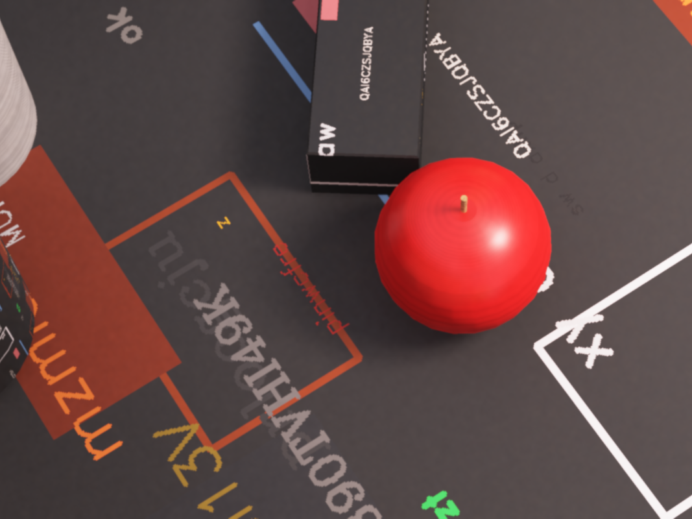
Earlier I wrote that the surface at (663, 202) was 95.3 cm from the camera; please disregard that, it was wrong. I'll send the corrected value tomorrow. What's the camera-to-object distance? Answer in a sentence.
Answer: Relative to the camera, the surface at (663, 202) sits at a depth of 73.8 cm.
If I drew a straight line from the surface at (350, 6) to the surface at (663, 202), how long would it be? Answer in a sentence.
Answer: As the crow flies, the surface at (350, 6) to the surface at (663, 202) is 15.8 cm.
